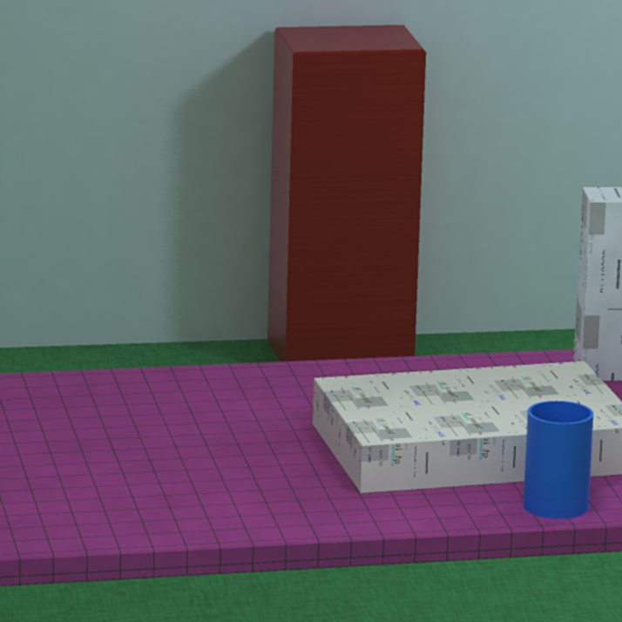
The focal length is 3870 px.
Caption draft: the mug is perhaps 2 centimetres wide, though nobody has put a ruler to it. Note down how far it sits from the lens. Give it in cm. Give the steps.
Physical size ≈ 6.6 cm
Edge pixels: (526, 458), (591, 461)
Apparent size = sqrt((591 - 526)^2 + (461 - 458)^2) = 65 px
Distance from the camera = focal length * physical size / apparent size = 3870 * 6.6 / 65 = 393.0 cm
